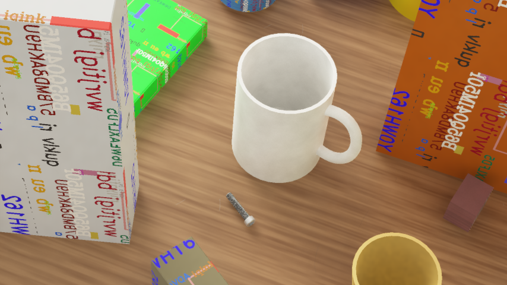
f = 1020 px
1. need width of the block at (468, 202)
About 26 mm
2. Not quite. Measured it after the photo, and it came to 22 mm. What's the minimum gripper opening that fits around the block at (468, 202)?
22 mm
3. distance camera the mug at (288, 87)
About 788 mm
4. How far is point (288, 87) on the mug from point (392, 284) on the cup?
About 172 mm
